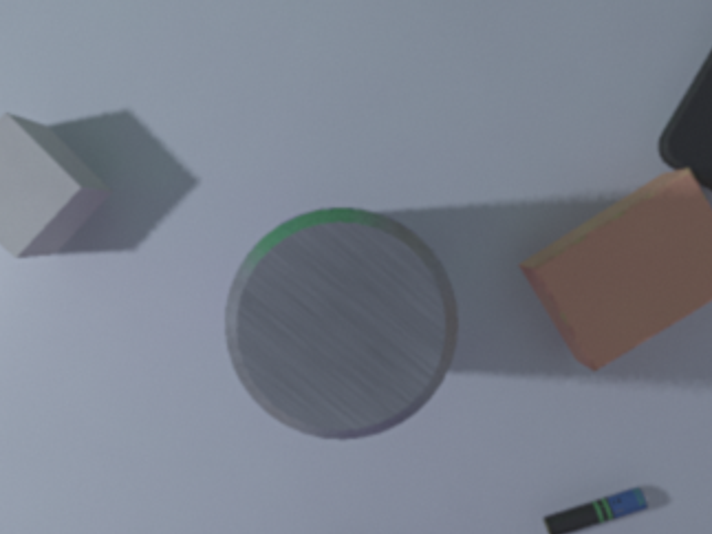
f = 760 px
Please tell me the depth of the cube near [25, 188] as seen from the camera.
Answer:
Maybe 29.3cm.
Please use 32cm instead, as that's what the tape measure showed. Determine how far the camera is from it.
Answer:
It's 32cm.
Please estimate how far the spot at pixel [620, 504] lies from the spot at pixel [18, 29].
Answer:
I get 35.6cm.
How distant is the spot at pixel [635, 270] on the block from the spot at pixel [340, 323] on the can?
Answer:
It comes to 16.1cm.
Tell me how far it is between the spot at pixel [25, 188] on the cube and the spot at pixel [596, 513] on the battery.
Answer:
It comes to 29.6cm.
